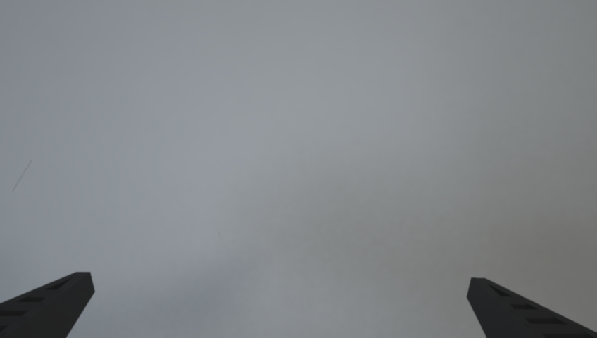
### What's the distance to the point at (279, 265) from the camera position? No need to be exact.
Approx. 18cm

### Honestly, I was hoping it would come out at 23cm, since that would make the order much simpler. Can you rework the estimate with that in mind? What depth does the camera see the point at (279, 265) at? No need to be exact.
Approx. 18cm

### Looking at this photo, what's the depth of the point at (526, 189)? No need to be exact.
Approx. 18cm

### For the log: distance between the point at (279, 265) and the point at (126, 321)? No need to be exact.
Approx. 9cm

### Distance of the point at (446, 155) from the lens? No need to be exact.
Approx. 18cm

